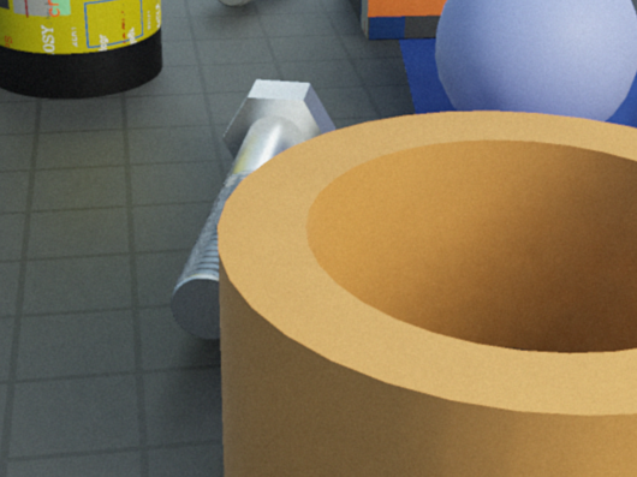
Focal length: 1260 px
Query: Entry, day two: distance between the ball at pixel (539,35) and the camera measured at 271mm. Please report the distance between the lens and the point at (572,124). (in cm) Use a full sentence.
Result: Measured from the camera, the point at (572,124) is 21.2 centimetres away.
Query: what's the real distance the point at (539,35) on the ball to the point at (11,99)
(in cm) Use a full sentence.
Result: As the crow flies, the point at (539,35) on the ball to the point at (11,99) is 13.8 centimetres.
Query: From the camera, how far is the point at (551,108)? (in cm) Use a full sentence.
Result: The depth of the point at (551,108) is 27.7 centimetres.
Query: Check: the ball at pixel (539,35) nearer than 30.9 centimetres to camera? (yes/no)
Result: yes
